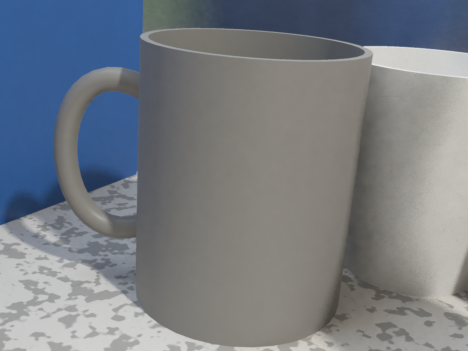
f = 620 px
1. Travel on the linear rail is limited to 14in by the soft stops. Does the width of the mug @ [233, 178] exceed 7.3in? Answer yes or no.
No
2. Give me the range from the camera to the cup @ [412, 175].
10.3in
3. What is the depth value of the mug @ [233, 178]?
8.6in
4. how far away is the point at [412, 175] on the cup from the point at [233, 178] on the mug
3.5in
